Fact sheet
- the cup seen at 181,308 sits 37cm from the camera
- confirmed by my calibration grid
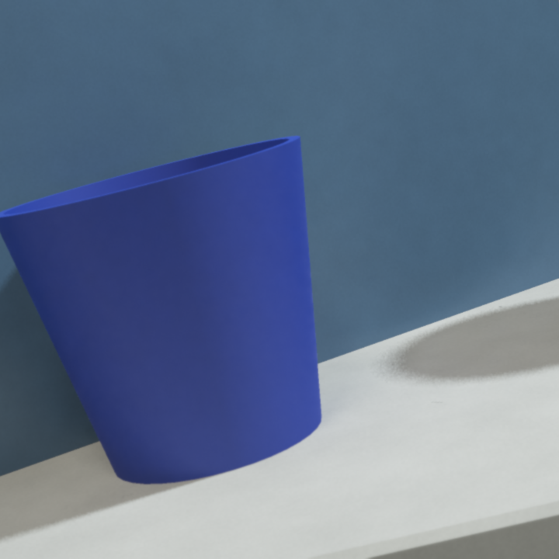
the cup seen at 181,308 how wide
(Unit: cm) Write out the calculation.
Distance from the camera = 37.0 cm (given)
Opposite edges: (58, 354), (311, 287)
Size in pixels = √((311 − 58)² + (354 − 287)²) = 262 px
Focal length ≈ 1220 px
Actual size = distance from the camera × size in pixels ÷ focal length = 37.0 × 262 ÷ 1220 = 7.9 cm
